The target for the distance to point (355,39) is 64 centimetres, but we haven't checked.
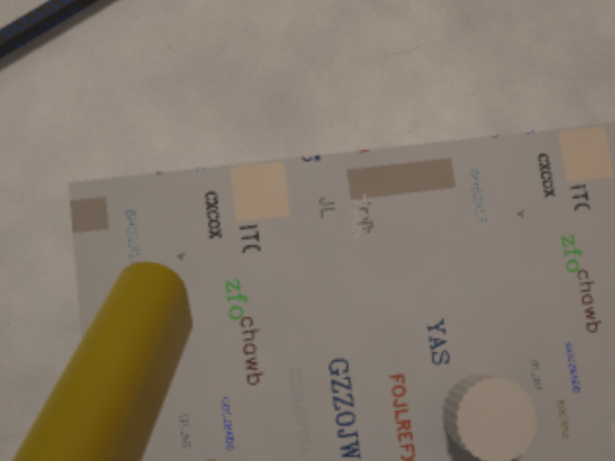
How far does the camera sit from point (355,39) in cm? 27.5 centimetres
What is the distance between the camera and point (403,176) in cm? 25.5 centimetres
